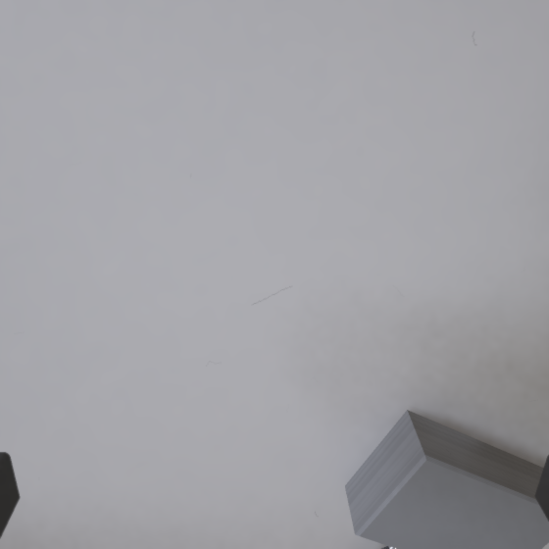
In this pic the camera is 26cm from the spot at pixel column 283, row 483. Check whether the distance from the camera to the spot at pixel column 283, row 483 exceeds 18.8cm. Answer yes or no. Yes.
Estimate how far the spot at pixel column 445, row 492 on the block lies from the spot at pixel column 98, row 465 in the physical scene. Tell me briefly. Straight line: 15cm.
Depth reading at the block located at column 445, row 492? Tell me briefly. The camera is 22.7cm from the block located at column 445, row 492.
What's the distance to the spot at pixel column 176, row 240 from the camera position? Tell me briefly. The depth is 20.1cm.
